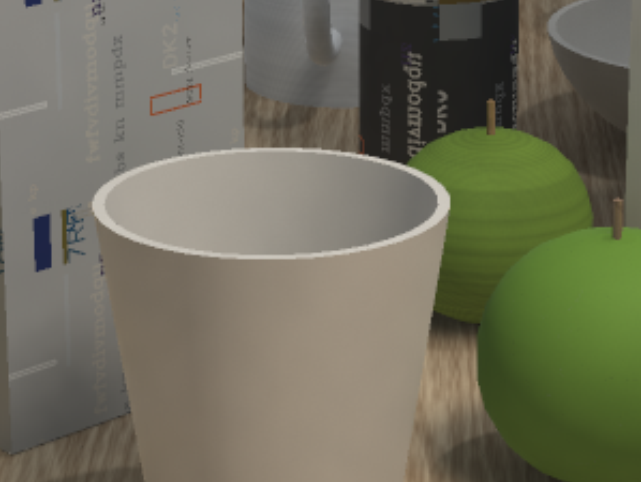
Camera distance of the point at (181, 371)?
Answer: Roughly 70.2 centimeters from the viewpoint.
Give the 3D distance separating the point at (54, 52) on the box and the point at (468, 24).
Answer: Approximately 22.6 centimeters.
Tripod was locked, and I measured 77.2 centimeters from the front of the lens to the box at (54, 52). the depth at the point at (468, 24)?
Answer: It's 96.5 centimeters away.
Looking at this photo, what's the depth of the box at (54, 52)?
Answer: Based on your figure, 77.2 centimeters.
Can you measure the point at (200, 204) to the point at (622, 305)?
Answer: Straight line: 11 centimeters.
